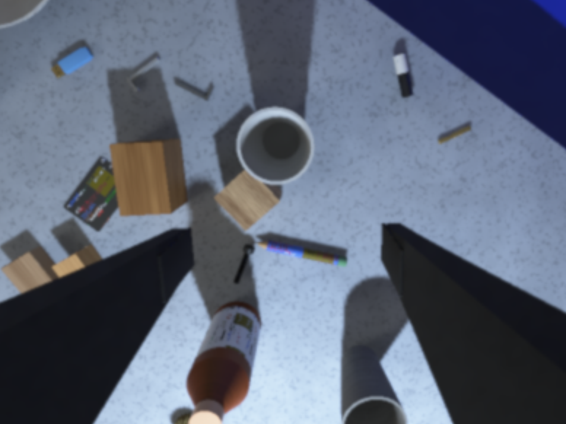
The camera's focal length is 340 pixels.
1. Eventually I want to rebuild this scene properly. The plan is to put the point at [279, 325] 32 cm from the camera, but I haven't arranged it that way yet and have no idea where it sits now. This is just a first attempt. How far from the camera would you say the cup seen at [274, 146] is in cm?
42.6 cm.
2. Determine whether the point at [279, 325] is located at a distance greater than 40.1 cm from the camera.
Yes.
